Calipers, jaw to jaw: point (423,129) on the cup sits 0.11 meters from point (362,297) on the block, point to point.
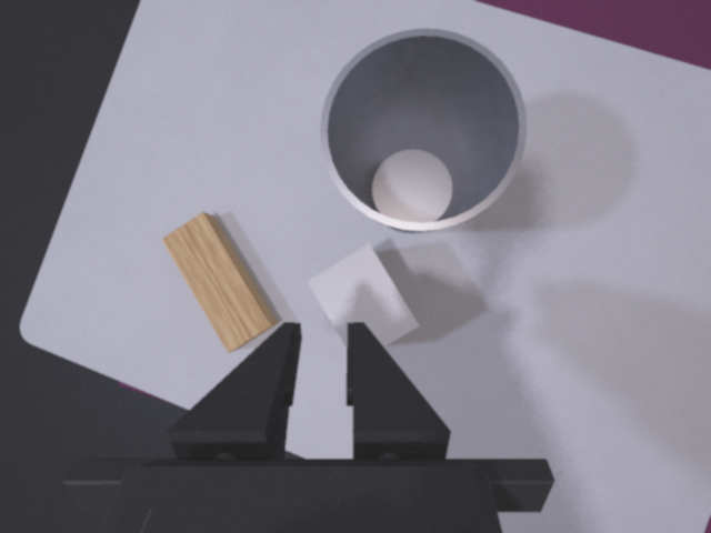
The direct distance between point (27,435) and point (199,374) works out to 1.02 meters.
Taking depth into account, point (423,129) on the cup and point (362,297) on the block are 0.11 meters apart.
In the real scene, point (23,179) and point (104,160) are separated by 0.96 meters, point to point.
